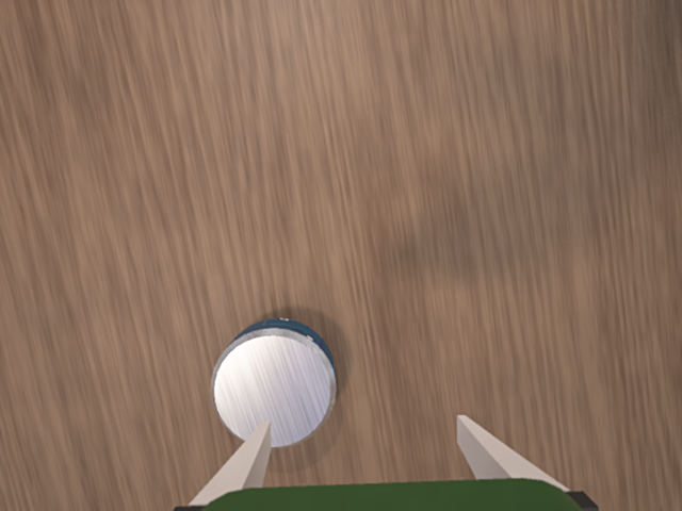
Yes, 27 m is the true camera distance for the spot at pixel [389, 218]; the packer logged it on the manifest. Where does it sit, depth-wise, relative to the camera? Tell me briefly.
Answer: 27 m can't be right. It looks like about 26.9 cm.
